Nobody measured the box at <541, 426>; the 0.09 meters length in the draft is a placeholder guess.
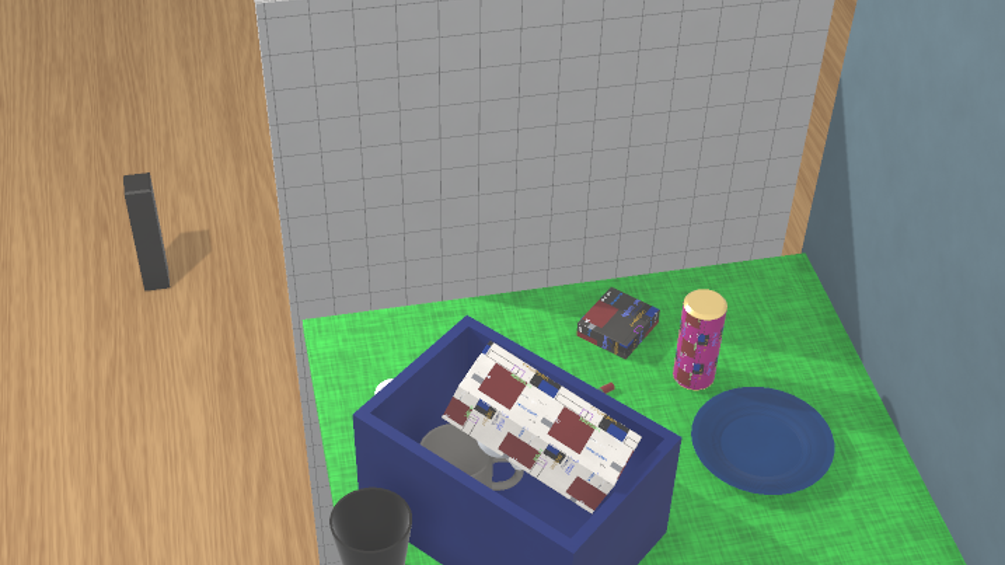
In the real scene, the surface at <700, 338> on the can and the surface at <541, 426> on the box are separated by 0.34 meters, point to point.
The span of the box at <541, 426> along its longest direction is 0.19 meters.
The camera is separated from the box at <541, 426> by 1.59 meters.
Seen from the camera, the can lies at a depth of 1.84 meters.
